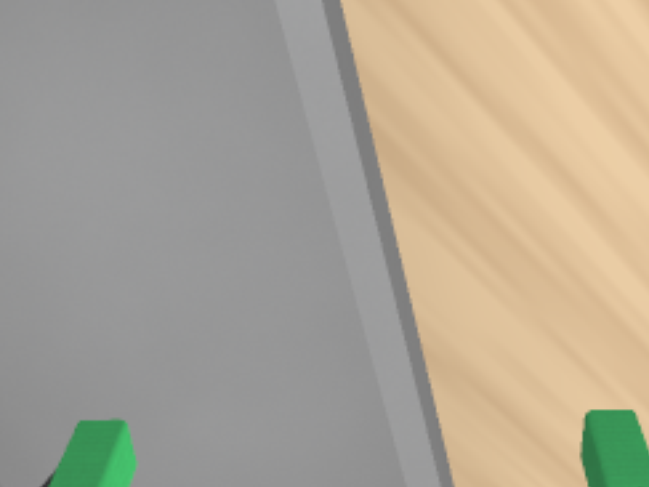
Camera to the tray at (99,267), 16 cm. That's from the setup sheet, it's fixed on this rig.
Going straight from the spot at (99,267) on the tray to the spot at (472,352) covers 7.3 cm.
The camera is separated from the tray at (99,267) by 16 cm.
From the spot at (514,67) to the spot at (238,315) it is 6.8 cm.
